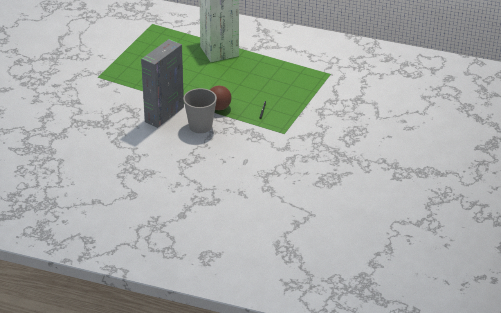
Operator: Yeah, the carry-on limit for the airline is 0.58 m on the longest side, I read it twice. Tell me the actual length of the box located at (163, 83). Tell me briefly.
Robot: The overall length of the box located at (163, 83) works out to 0.18 m.
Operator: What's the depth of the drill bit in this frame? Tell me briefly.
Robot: The z-distance from the camera to the drill bit is 2.92 m.
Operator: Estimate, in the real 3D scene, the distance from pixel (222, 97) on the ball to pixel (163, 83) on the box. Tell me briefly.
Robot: Straight-line distance, pixel (222, 97) on the ball to pixel (163, 83) on the box: 0.15 m.
